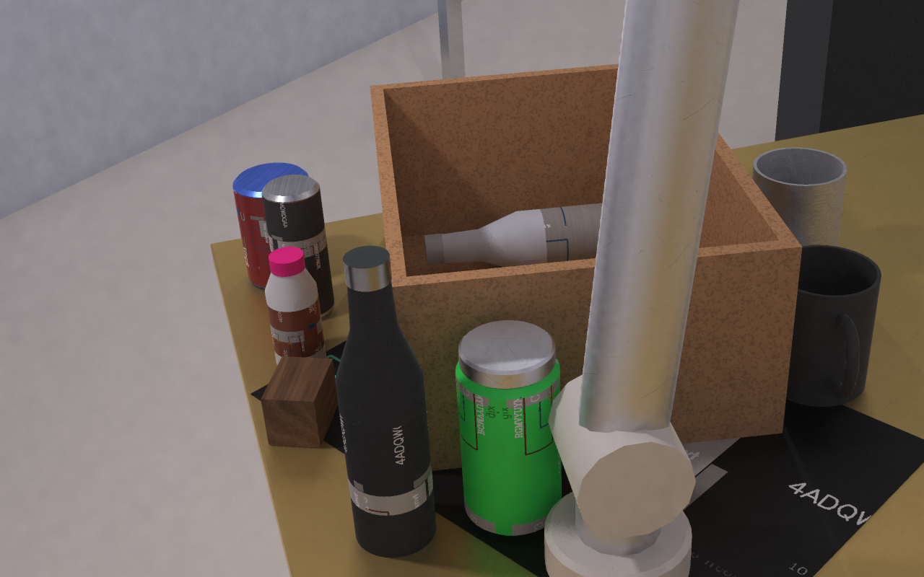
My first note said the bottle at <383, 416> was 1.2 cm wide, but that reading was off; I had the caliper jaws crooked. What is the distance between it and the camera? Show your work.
Real size ≈ 5.8 cm
Endpoints: (339, 407), (425, 396)
Apparent size = √((425 - 339)² + (407 - 396)²) = 87 px
Focal length ≈ 1190 px
Distance from the camera = focal length × real size / apparent size = 1190 × 5.8 / 87 = 79.3 cm
